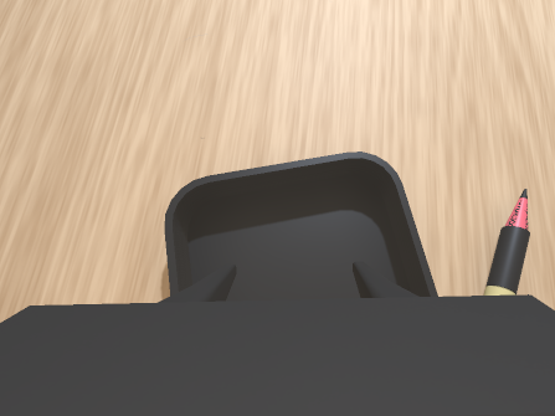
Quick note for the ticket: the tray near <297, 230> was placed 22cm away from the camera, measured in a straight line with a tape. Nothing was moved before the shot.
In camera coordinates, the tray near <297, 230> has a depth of 22cm.
